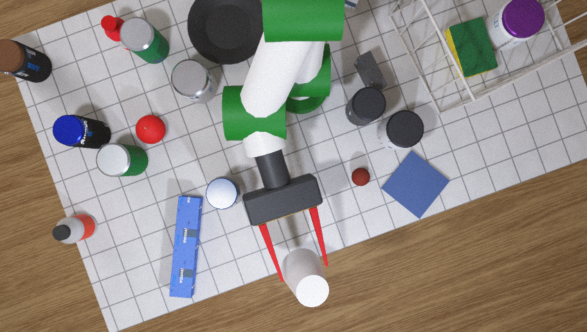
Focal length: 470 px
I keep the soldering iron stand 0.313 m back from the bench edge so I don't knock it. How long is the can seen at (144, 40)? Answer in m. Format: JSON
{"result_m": 0.117}
